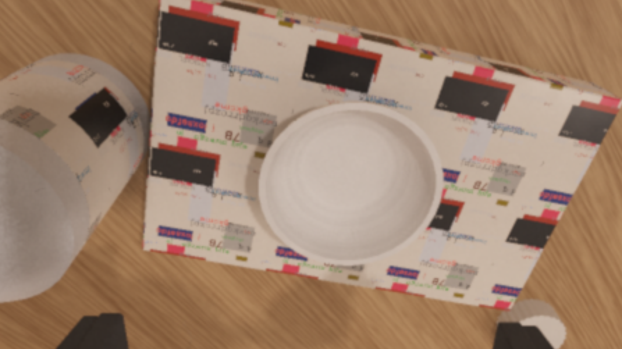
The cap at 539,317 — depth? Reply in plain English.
Seen from the camera, the cap at 539,317 lies at a depth of 0.302 m.
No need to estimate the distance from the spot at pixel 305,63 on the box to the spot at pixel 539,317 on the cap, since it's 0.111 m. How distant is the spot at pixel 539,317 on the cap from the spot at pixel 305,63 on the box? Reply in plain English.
The distance from the spot at pixel 305,63 on the box to the spot at pixel 539,317 on the cap is 0.111 m.
